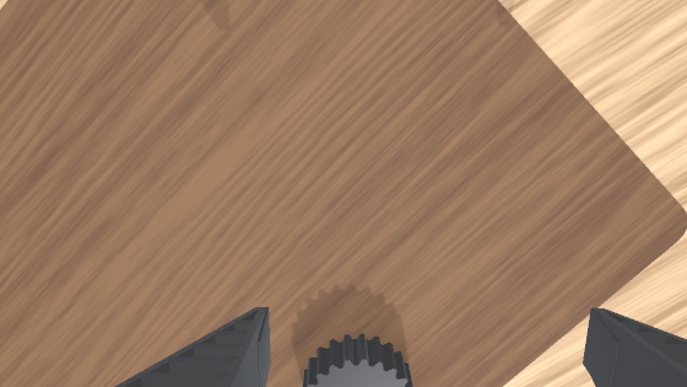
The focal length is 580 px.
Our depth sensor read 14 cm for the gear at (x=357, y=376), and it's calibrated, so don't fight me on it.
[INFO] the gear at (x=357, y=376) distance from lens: 14 cm
